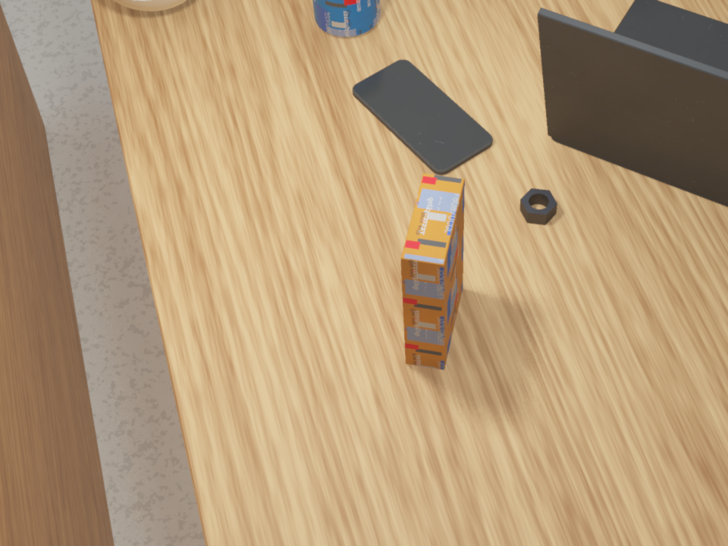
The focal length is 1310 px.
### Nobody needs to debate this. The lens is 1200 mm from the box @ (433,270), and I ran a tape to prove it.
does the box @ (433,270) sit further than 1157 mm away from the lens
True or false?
true

